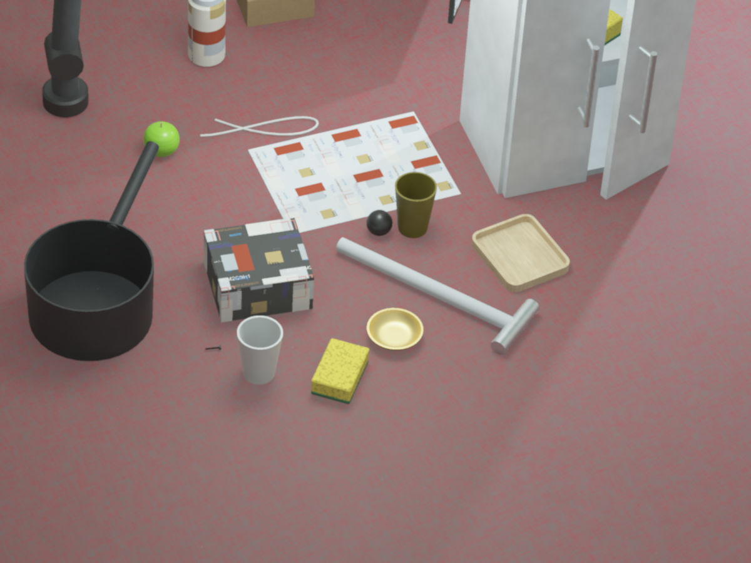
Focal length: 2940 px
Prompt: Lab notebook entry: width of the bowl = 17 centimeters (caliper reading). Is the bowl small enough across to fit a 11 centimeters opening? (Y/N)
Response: N

